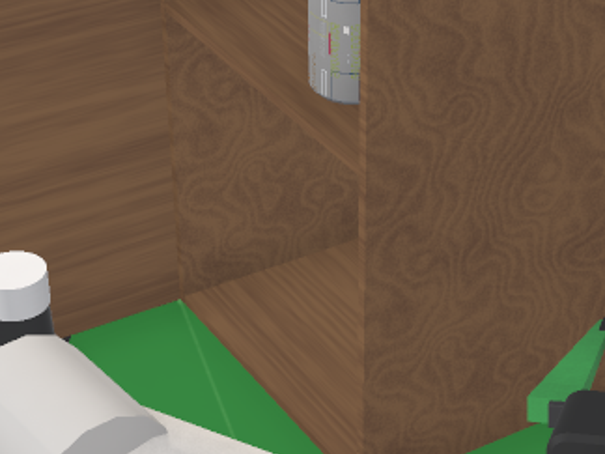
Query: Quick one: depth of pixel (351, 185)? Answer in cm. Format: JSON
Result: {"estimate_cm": 128.2}
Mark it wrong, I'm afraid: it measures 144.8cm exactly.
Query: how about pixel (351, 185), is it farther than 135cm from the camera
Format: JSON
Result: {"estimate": true}
